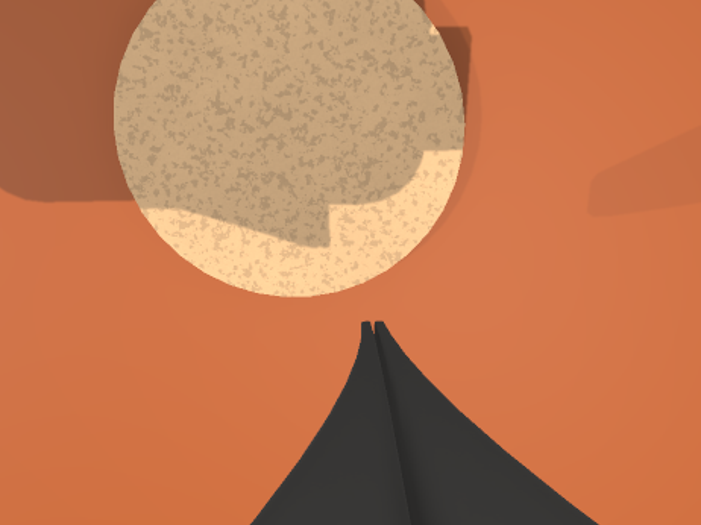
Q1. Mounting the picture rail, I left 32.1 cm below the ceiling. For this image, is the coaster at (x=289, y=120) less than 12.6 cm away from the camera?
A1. No.

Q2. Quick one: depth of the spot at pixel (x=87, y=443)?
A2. 22 cm.

